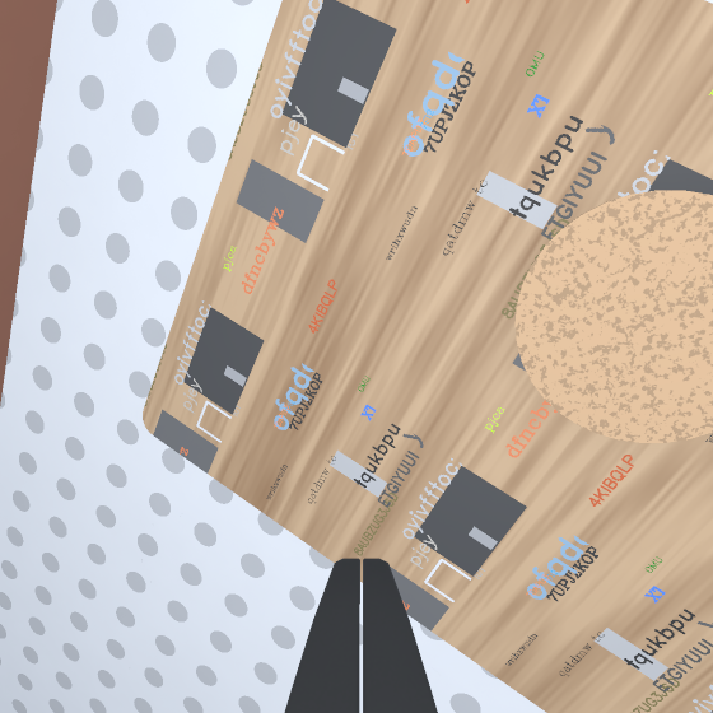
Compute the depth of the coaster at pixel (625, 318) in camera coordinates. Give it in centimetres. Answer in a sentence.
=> It's 21.5cm away.
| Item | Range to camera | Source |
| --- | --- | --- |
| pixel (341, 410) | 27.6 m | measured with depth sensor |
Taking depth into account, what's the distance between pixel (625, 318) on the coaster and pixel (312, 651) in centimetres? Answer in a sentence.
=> I'd say 17.8cm.
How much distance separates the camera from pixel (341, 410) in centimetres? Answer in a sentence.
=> That 27.6 m doesn't fit this picture. I'd estimate 27.6cm.
